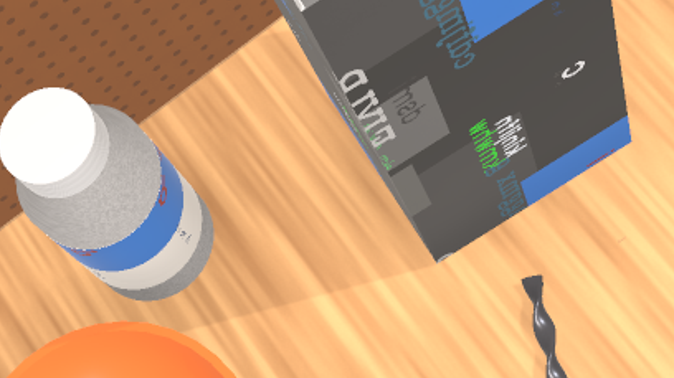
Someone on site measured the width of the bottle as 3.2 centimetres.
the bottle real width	3.2 centimetres.
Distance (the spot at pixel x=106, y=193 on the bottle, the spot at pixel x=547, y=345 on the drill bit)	11.2 centimetres.
